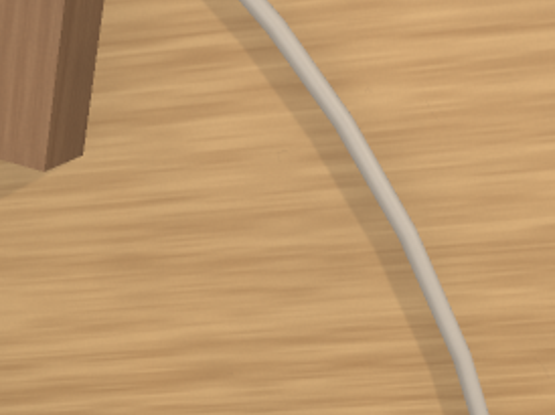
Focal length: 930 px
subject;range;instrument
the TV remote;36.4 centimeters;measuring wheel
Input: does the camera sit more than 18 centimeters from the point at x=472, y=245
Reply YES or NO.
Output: YES
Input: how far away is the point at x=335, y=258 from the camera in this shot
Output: 23.6 centimeters
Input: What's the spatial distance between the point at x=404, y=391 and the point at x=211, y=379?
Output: 5.2 centimeters
